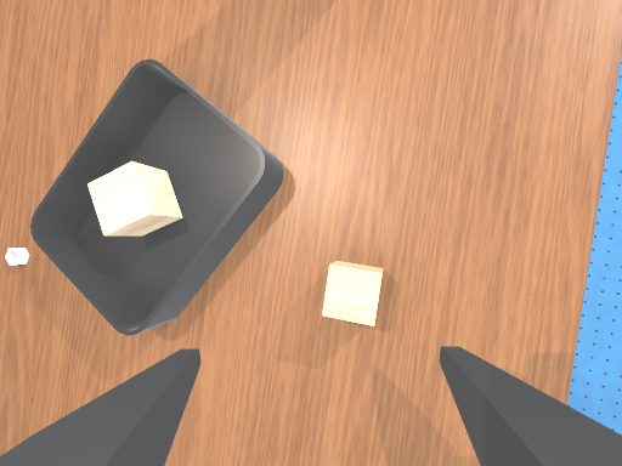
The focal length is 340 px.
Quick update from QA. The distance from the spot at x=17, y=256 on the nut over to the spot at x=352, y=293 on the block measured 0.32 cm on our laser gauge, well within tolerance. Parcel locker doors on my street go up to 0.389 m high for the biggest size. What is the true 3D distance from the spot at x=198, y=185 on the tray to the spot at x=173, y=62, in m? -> About 0.11 m
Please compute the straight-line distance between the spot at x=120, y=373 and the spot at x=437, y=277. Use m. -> About 0.28 m
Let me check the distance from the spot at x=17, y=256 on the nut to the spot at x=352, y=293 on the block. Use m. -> About 0.316 m, going by the photo. Is 0.32 cm a typo?
